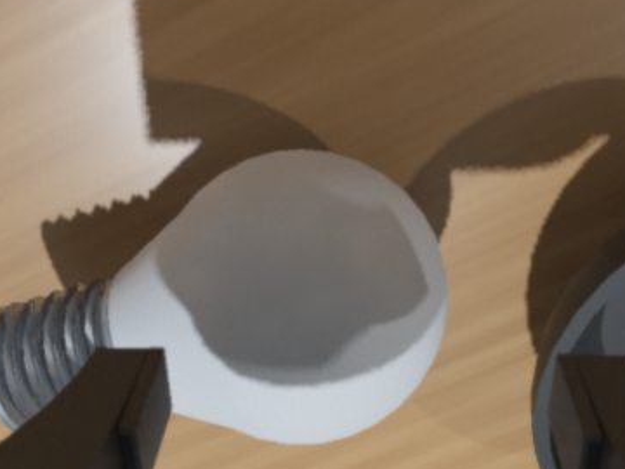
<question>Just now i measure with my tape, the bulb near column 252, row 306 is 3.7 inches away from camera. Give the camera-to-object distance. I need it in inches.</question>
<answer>3.7 inches.</answer>
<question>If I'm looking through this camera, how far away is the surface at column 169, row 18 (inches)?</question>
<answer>4.6 inches.</answer>
